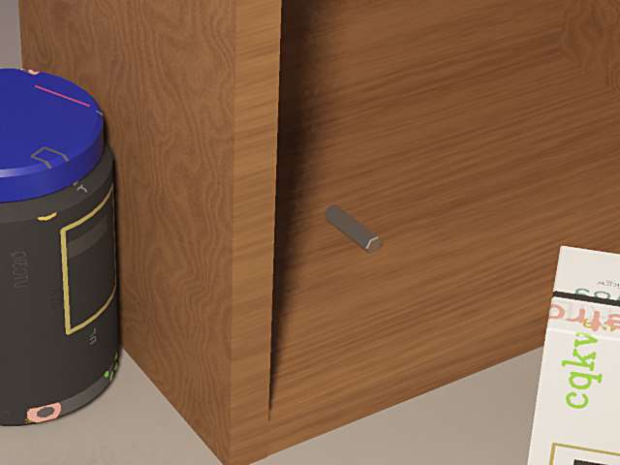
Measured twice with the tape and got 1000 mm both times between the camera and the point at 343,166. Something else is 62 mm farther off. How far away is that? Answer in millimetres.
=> 1062 mm
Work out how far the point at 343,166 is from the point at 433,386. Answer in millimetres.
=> 172 mm
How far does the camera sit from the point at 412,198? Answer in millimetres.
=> 977 mm
